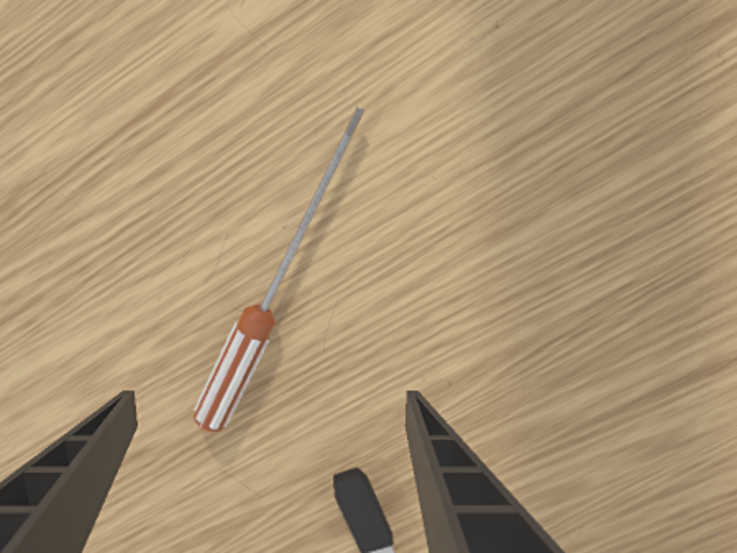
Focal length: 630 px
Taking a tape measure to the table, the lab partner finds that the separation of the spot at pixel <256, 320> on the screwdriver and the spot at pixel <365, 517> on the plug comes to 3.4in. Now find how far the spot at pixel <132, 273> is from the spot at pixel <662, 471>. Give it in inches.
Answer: 7.8in
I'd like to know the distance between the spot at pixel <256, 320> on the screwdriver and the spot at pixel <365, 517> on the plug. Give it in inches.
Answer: 3.4in
